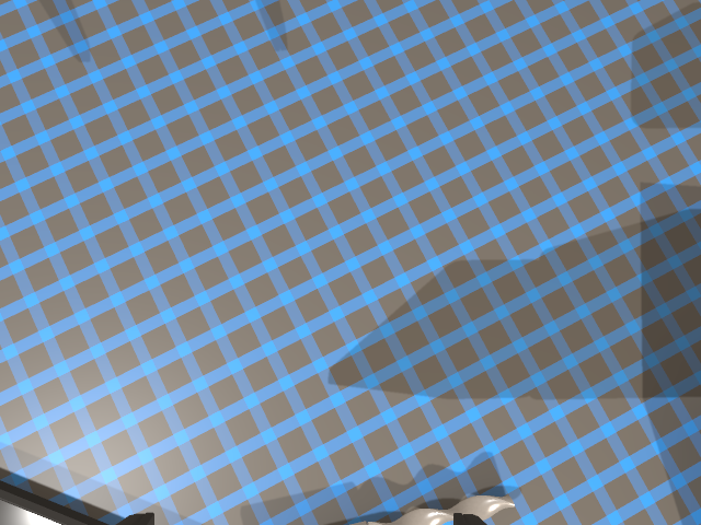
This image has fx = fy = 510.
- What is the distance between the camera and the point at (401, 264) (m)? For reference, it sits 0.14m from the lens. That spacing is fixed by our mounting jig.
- 0.14m.
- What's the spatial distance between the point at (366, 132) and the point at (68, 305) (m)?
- Approximately 0.093m.
